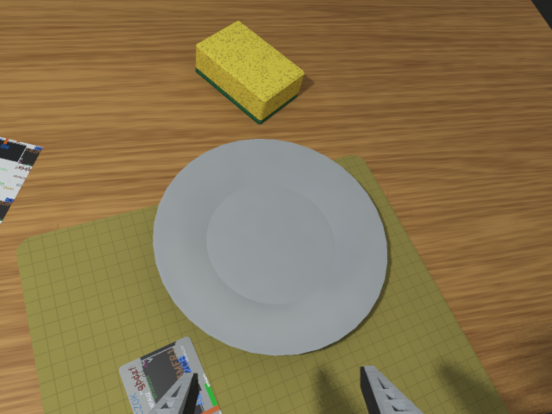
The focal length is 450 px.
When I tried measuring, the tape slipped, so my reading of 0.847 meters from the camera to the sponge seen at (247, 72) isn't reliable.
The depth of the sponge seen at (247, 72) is 0.441 meters.
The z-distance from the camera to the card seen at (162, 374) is 0.326 meters.
